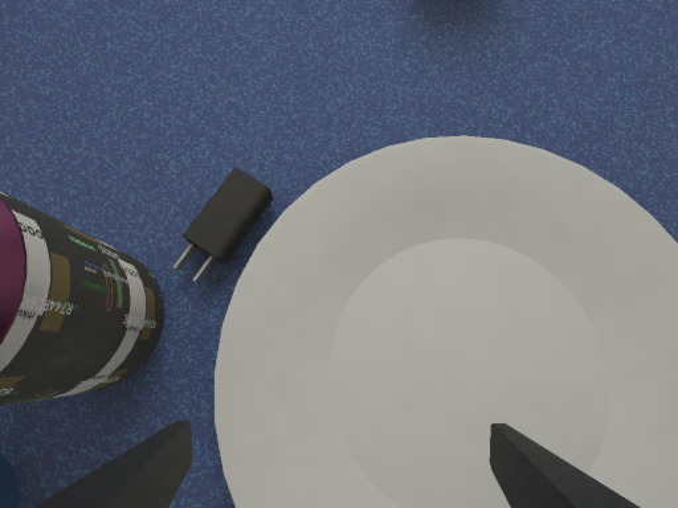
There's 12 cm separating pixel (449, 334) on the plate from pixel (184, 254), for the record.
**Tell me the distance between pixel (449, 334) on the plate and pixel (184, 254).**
12 cm.

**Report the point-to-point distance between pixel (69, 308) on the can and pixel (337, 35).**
18.4 cm.

